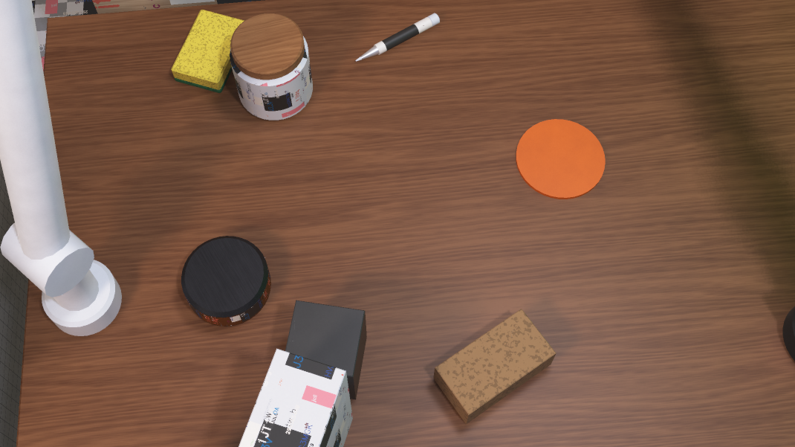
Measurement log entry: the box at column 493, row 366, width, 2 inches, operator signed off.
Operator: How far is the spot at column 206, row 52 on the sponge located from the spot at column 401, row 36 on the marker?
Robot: Straight line: 8 inches.
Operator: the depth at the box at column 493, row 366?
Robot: 33 inches.
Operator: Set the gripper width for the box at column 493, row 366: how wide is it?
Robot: It's 2 inches, as stated.
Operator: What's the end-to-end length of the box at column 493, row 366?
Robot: 4 inches end to end.
